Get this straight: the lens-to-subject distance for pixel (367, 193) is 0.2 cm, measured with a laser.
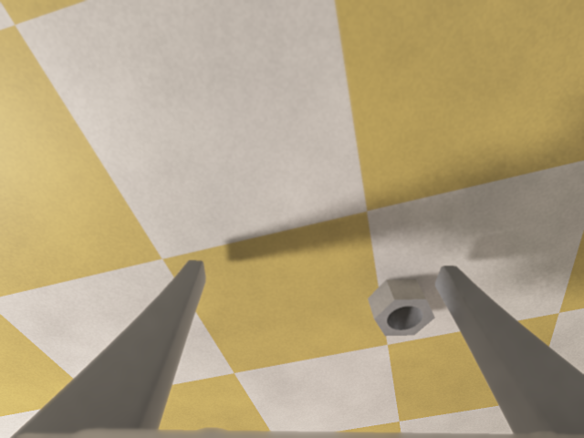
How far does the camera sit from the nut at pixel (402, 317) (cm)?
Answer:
roughly 10.1 cm
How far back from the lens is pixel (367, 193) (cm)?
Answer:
About 8.1 cm, going by the photo. Is 0.2 cm a typo?
